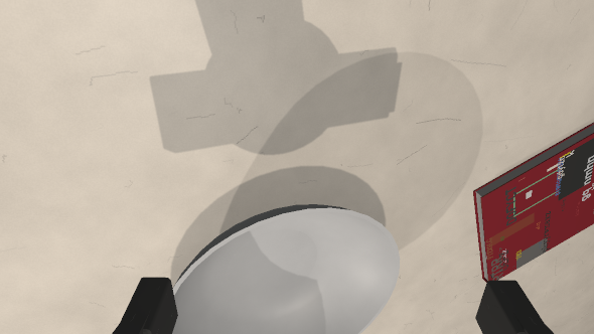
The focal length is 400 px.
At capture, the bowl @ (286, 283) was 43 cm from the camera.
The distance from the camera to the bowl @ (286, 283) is 43 cm.
